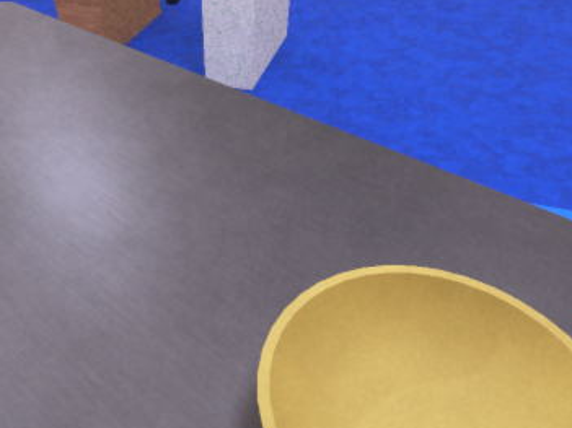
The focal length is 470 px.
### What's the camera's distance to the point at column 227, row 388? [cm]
13.5 cm

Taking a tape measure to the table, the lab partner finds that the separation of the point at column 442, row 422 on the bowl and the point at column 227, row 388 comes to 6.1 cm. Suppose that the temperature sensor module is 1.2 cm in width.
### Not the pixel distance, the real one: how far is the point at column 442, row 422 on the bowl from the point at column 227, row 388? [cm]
6.1 cm

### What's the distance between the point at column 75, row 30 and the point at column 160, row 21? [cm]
235.1 cm

